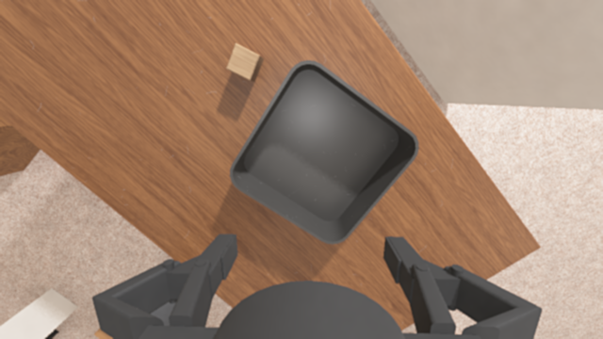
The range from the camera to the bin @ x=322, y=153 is 370 millimeters.
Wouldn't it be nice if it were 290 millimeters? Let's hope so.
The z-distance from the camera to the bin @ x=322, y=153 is 370 millimeters.
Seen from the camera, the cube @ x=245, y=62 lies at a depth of 307 millimeters.
